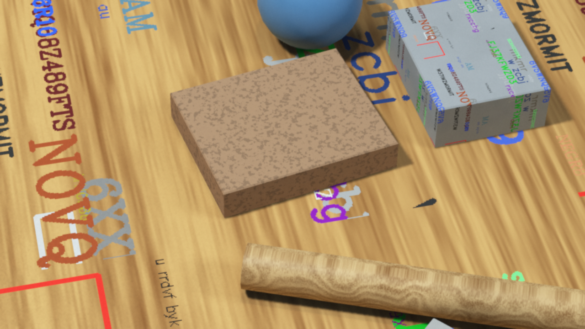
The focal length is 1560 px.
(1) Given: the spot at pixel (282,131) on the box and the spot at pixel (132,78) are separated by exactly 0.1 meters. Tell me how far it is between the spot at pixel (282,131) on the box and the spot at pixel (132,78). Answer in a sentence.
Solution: It comes to 0.1 meters.
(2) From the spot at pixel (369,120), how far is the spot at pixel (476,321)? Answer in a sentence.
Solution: I get 0.13 meters.
